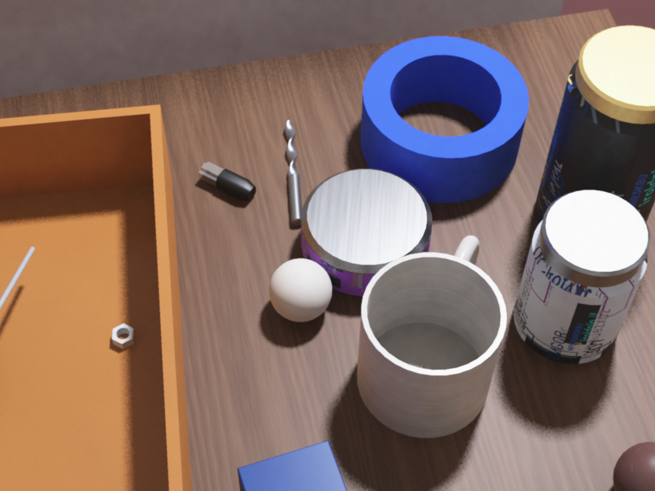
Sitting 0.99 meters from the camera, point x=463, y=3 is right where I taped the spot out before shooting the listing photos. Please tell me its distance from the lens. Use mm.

990 mm

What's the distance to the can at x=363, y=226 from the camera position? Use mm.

723 mm

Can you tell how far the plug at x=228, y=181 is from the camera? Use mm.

771 mm

